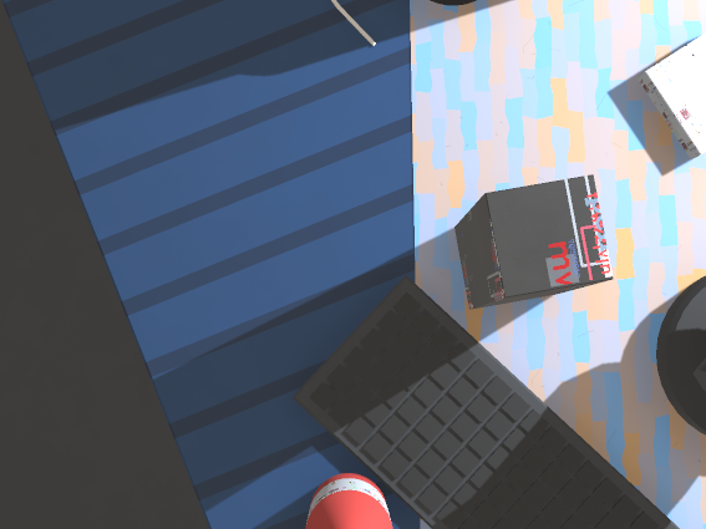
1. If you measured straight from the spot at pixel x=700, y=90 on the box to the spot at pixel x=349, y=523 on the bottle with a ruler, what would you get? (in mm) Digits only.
440
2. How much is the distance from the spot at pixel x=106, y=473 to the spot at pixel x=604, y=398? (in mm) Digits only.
809
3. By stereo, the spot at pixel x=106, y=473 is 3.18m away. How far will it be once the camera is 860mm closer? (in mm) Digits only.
2320
